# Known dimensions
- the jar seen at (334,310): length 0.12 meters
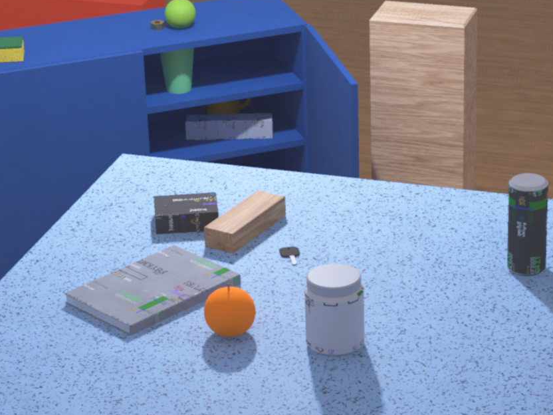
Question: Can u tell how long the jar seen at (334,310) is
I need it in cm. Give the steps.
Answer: True size = 12.0 cm (given)
So the length is 12.0 cm.
